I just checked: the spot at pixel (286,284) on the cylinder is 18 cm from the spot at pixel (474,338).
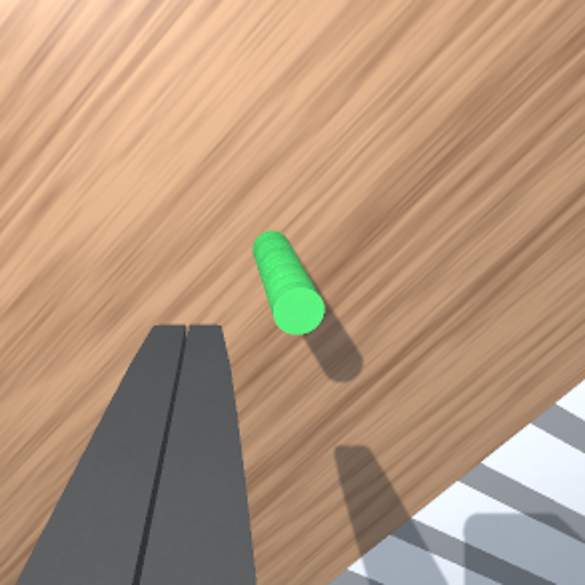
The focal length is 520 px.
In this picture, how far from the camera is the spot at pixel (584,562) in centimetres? roughly 46 cm
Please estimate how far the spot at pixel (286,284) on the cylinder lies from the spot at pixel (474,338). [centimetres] 18 cm
